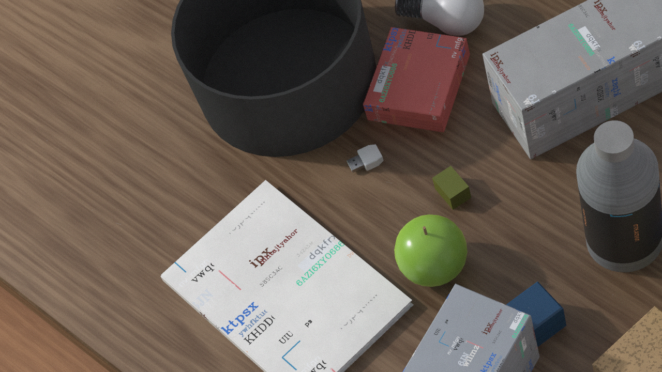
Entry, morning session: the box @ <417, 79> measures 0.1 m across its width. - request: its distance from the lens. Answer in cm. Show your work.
Physical size ~ 10.0 cm, as given
Opposite edges: (377, 66), (456, 92)
Size in the image = sqrt((456 - 377)**2 + (92 - 66)**2) = 83 px
Focal length ~ 1850 px
Depth = focal length * physical size / size in the image = 1850 * 10.0 / 83 = 222.9 cm
